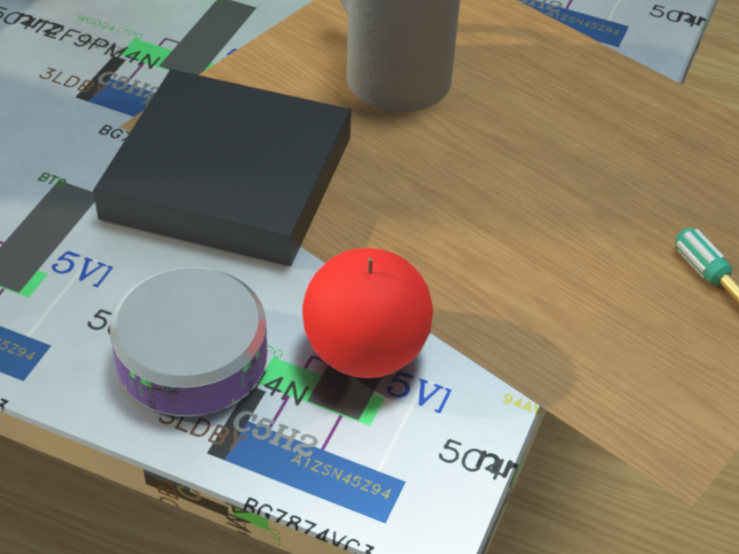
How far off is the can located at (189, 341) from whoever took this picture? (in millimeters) 681 millimetres
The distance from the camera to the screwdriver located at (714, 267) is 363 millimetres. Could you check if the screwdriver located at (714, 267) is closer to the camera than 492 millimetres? yes
